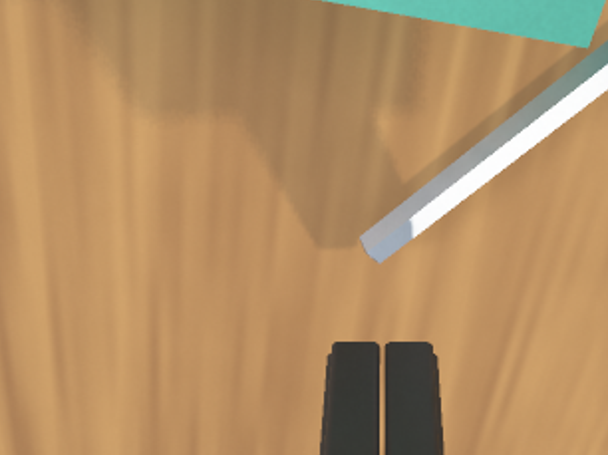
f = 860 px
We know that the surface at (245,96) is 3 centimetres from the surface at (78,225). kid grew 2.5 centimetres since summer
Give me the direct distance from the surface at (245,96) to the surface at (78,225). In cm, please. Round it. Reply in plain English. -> I'll go with the given 3 centimetres.
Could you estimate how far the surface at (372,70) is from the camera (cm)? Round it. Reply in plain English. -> Depth: 10 centimetres.
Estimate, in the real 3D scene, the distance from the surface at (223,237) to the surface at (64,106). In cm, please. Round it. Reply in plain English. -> 3 centimetres
